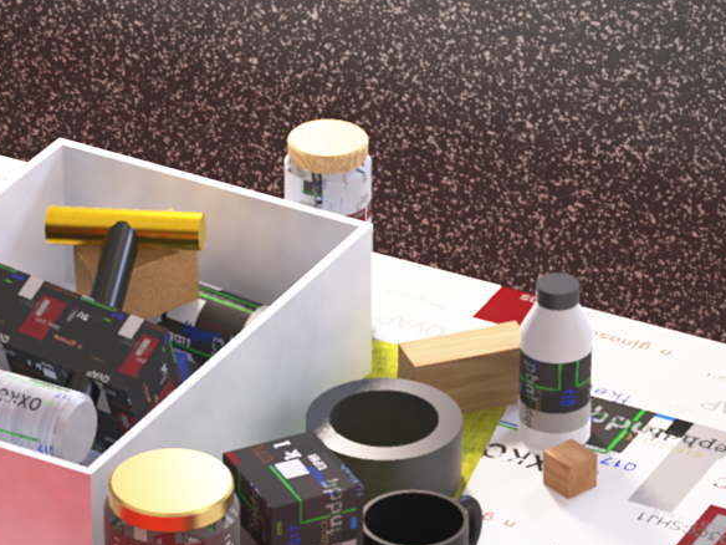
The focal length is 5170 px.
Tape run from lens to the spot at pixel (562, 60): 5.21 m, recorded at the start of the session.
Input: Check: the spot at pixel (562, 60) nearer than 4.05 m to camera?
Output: no
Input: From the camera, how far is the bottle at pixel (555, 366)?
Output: 4.76 m
